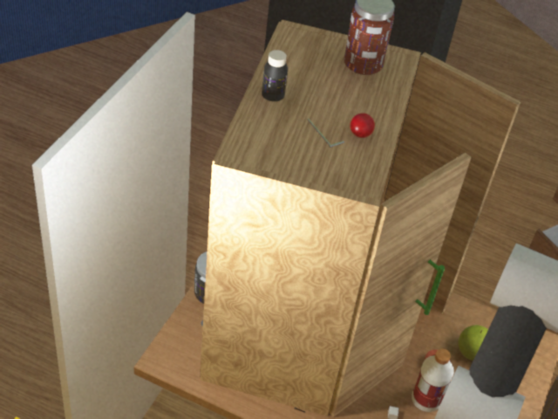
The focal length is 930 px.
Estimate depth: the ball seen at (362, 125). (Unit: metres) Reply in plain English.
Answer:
That's 1.57 m.
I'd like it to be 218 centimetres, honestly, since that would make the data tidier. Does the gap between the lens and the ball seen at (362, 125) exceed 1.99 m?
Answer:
No
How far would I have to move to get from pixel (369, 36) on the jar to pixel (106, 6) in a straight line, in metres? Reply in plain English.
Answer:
About 2.54 m apart.
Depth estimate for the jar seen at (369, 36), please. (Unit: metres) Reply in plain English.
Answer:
That's 1.66 m.
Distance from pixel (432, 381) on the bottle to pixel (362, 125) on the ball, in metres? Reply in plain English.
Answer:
Close to 0.61 m.
